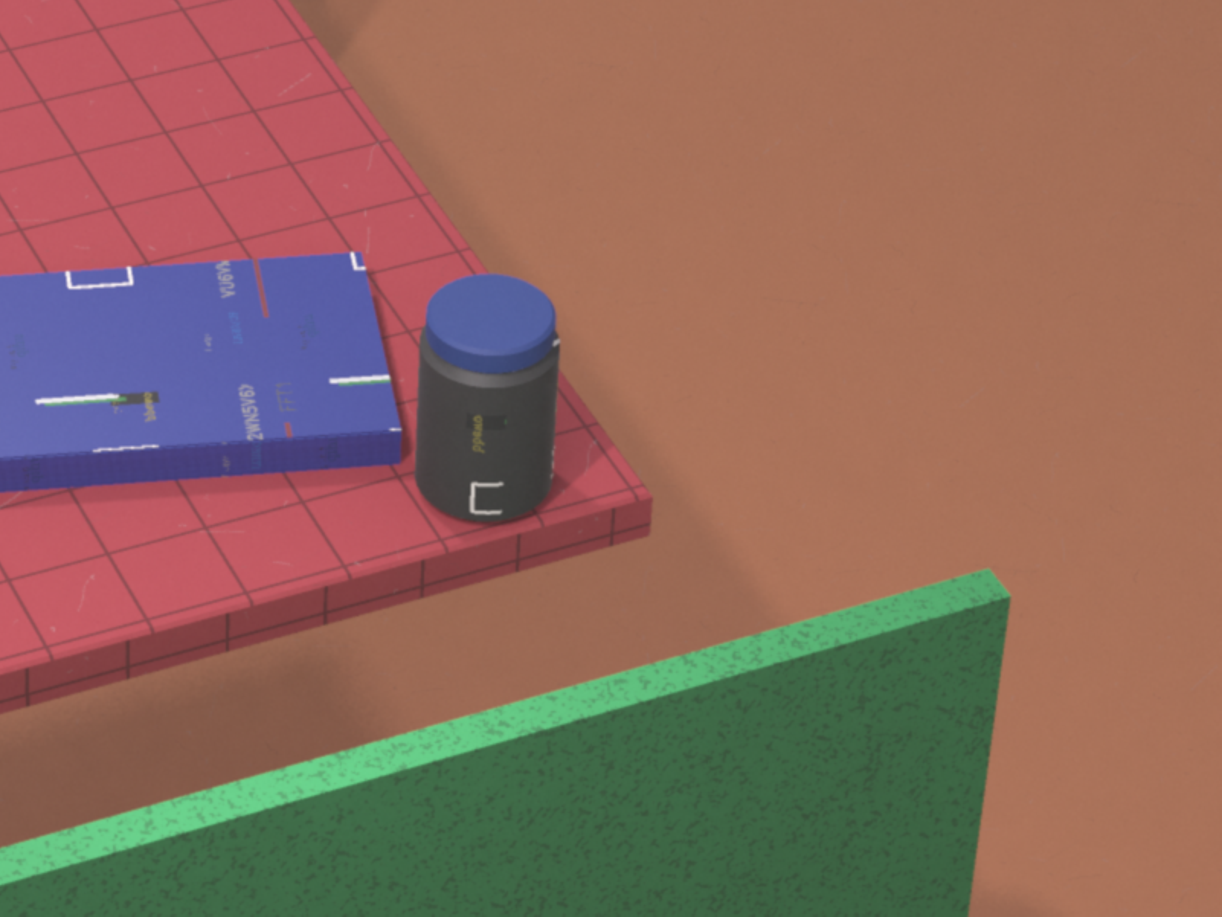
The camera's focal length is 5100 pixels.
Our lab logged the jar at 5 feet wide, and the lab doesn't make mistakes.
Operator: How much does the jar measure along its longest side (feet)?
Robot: About 0.4 feet, I think.
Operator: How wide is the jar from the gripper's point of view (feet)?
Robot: About 0.2 feet, going by the photo. Is 5 feet a typo?
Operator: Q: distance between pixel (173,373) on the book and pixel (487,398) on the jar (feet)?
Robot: Roughly 0.6 feet in a straight line.
